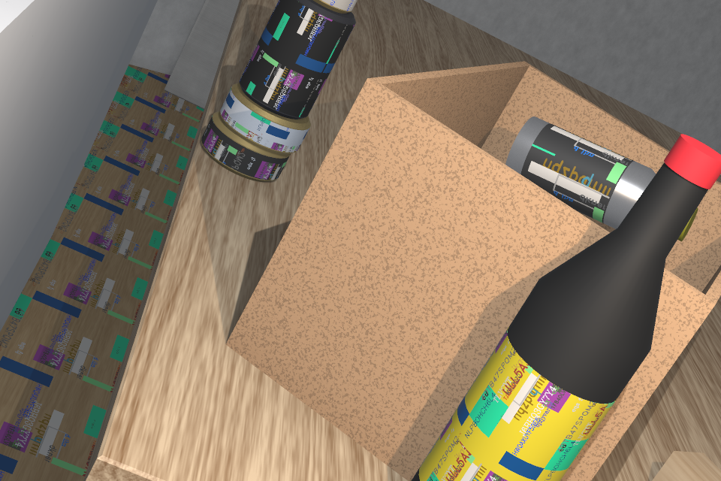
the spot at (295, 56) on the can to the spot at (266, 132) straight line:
8 cm
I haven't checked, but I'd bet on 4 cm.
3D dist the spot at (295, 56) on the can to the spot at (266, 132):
8 cm
